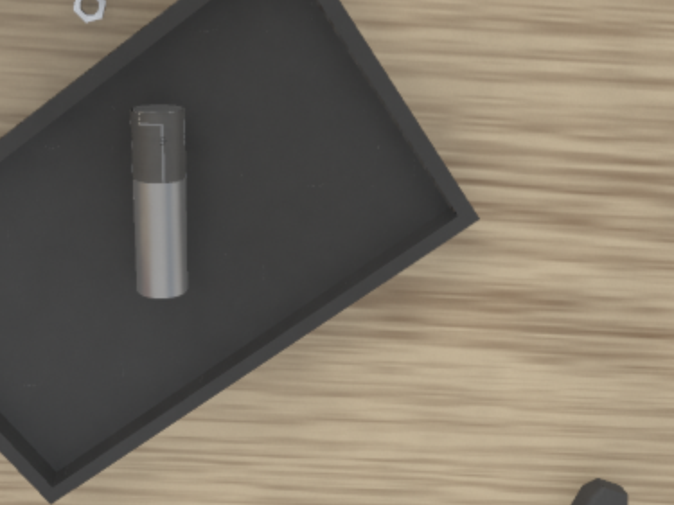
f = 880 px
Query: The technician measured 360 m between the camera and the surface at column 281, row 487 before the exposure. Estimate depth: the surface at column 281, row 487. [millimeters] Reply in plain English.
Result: It looks closer to 361mm, so I'd double-check that 360 m.
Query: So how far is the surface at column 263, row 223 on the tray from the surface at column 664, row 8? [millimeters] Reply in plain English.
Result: ~155mm
